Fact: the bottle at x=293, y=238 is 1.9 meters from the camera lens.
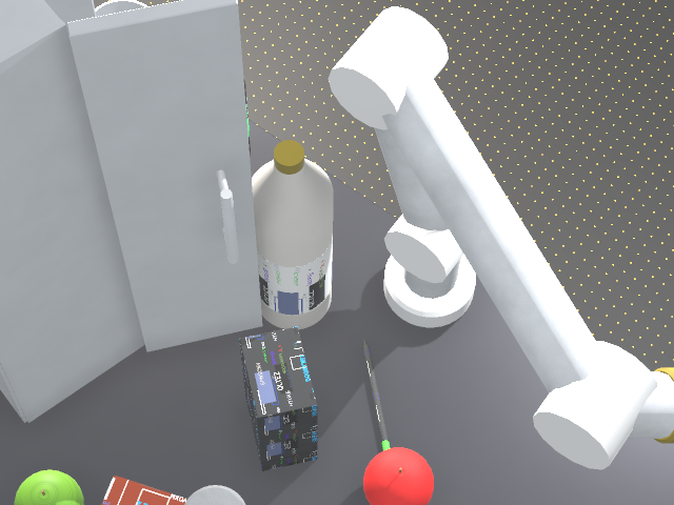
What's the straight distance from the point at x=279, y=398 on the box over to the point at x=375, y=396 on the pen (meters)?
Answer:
0.24
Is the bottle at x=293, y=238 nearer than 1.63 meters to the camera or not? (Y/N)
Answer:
N
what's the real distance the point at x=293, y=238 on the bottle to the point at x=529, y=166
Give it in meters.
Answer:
1.48
